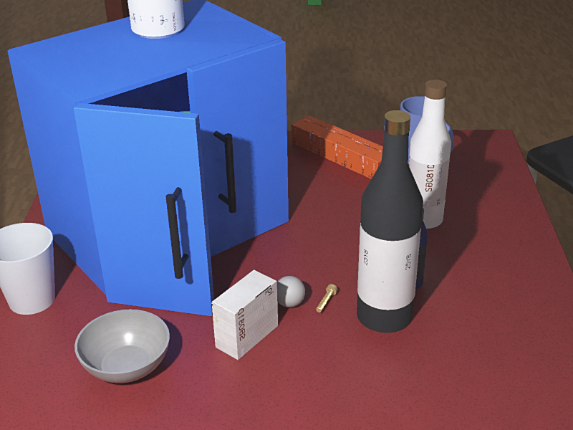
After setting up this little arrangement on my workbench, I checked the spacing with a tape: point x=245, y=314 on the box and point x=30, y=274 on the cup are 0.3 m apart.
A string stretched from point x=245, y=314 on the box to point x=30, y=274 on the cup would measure 0.3 m.
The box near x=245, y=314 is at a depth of 1.07 m.
